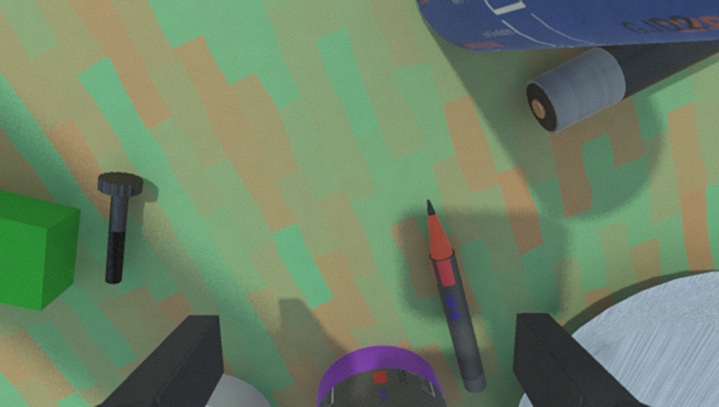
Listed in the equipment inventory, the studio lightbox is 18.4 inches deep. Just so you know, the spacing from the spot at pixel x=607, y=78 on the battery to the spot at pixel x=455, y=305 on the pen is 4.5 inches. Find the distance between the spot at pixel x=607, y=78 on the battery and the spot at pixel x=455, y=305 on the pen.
4.5 inches
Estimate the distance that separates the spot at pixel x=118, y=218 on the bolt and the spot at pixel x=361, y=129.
4.3 inches
